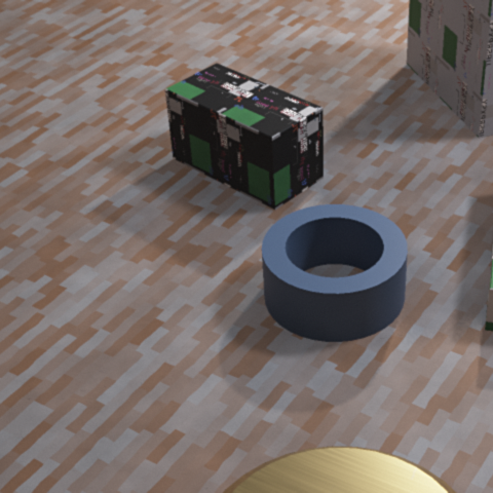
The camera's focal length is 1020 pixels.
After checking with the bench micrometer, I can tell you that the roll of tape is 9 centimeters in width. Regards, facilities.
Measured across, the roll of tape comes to 9 centimeters.
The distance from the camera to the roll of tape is 62 centimeters.
